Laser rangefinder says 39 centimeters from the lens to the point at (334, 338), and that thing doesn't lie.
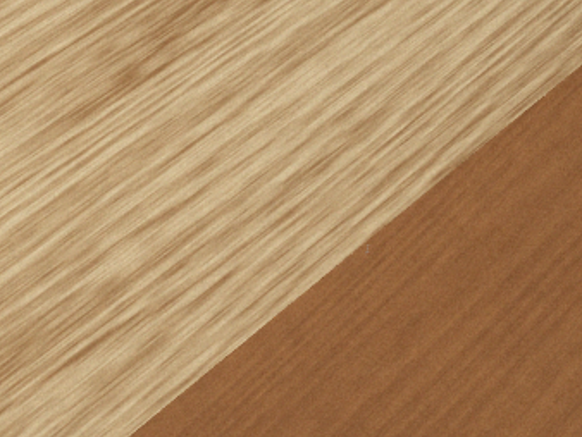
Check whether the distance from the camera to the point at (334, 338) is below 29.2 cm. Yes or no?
no
